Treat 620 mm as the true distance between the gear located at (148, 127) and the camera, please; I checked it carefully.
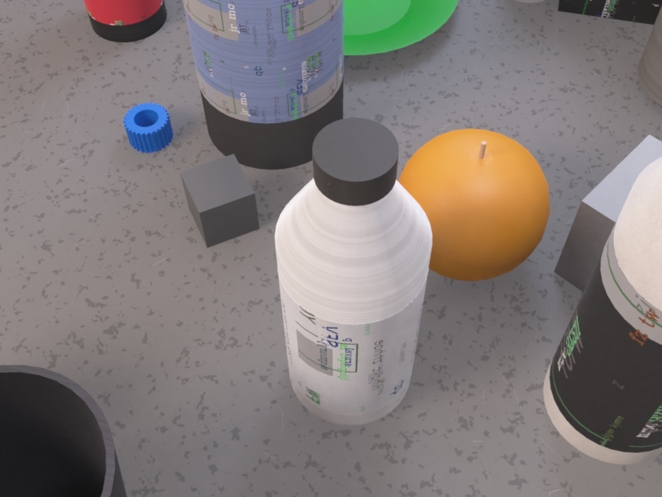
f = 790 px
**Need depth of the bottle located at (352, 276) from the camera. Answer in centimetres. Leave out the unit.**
37.3

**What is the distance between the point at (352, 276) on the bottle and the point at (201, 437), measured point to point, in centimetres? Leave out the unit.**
18.3

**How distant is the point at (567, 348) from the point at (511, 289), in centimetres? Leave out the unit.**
10.7

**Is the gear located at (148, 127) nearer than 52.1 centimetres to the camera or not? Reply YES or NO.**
NO.

